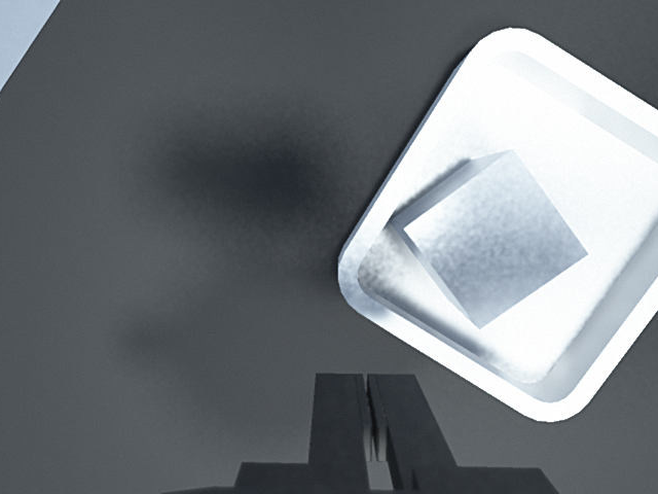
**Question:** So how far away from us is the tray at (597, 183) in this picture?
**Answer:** 17.3 centimetres

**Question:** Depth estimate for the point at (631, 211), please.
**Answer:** 17.4 centimetres

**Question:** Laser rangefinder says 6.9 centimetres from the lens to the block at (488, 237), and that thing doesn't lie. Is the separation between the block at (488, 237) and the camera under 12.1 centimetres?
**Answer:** Yes

